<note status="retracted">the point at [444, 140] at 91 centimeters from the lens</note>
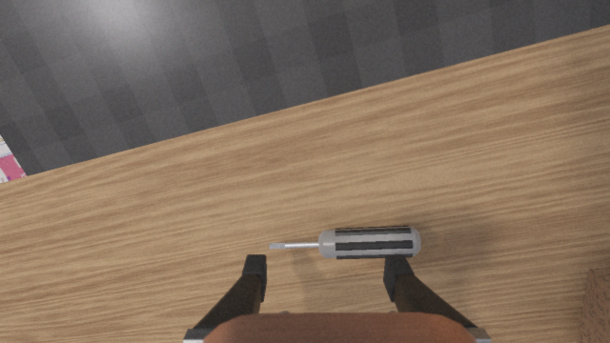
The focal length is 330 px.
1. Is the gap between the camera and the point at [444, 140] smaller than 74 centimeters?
Yes.
